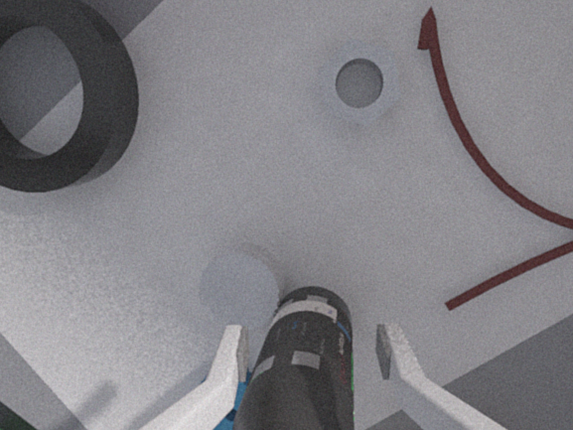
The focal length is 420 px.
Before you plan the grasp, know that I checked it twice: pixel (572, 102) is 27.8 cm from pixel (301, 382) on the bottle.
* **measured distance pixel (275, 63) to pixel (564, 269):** 28.3 cm
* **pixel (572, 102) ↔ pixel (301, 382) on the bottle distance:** 27.8 cm
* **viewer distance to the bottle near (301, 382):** 22.7 cm
